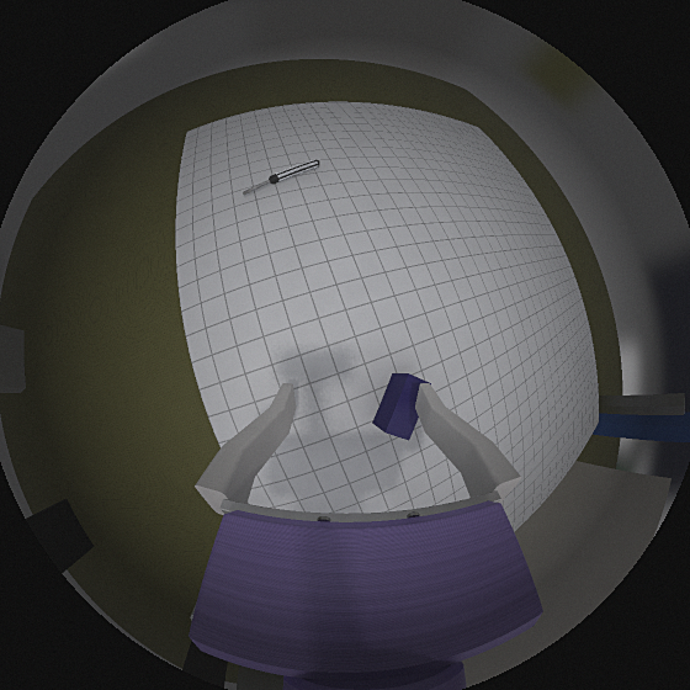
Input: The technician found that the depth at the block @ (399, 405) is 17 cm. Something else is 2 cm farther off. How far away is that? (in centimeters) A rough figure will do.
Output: 19
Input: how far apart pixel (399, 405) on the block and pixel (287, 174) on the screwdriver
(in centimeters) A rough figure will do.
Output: 27
